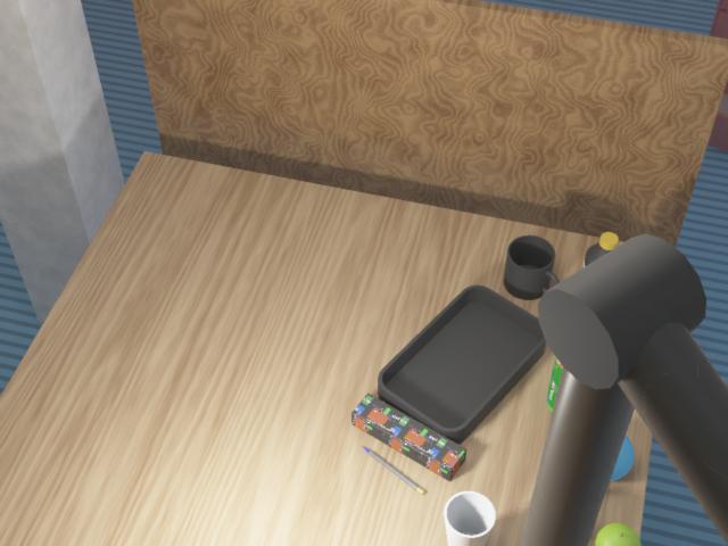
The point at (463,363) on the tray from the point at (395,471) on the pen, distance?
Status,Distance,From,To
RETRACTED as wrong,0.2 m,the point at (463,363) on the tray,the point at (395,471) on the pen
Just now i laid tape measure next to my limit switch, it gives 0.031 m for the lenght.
roughly 0.25 m
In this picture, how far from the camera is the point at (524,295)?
The point at (524,295) sits about 1.98 m away.
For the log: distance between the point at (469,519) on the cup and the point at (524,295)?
Estimated: 0.48 m.
